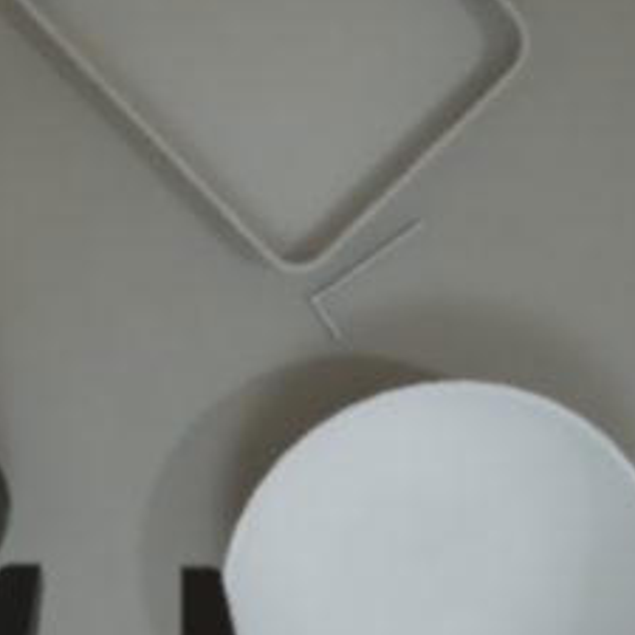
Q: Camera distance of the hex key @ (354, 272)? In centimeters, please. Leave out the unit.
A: 36.3
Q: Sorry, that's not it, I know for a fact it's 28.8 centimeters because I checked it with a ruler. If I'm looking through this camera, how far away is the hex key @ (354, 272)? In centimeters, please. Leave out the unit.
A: 28.8
